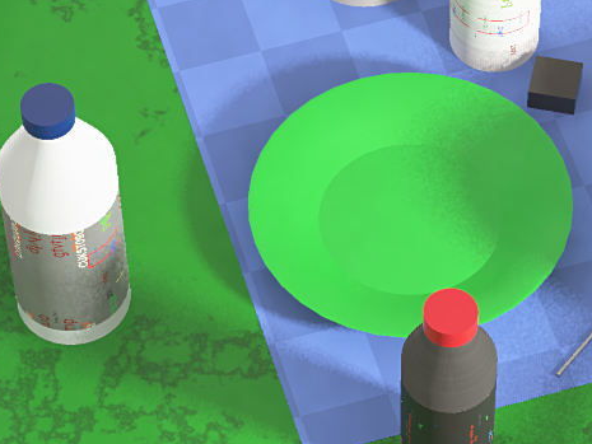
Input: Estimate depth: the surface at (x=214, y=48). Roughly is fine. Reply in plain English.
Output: Depth: 207 cm.
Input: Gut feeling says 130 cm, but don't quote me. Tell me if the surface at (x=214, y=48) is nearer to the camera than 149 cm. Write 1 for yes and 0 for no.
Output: 0
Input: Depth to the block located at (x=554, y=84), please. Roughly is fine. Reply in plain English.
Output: 203 cm, roughly.
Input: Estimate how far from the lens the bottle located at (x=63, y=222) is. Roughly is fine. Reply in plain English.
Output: 184 cm or so.
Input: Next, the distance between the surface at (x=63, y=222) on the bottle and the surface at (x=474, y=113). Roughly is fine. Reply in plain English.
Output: approx 31 cm
